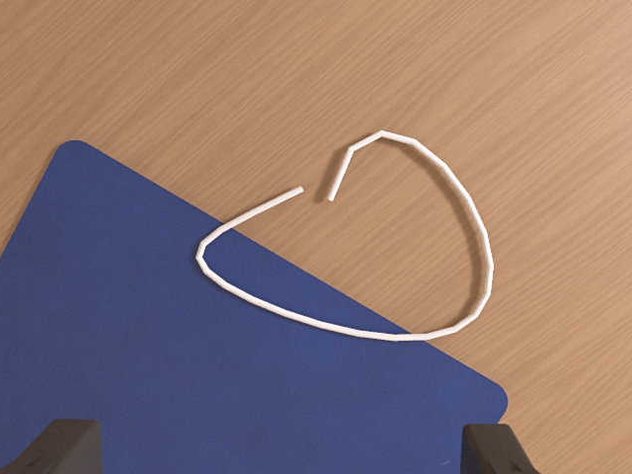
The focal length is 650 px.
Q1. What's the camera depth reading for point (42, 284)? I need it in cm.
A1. 34 cm

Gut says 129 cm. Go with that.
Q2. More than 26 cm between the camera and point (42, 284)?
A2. yes

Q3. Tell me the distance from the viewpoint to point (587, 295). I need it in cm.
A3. 33 cm

